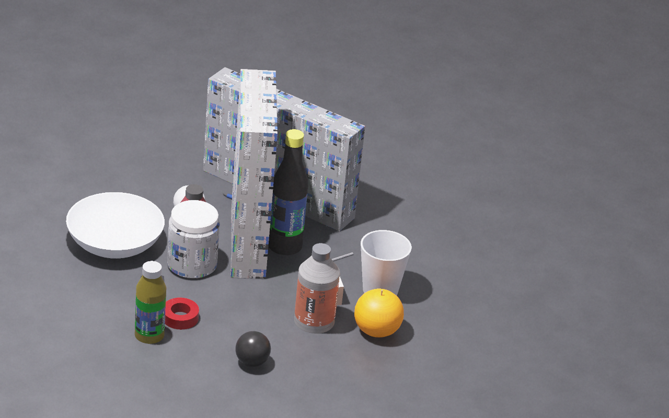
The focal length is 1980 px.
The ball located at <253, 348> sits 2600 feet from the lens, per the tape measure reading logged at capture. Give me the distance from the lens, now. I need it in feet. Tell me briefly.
About 10.3 feet, going by the photo. Is 2600 feet a typo?

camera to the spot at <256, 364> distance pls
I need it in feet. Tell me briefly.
I'd estimate 10.3 feet.

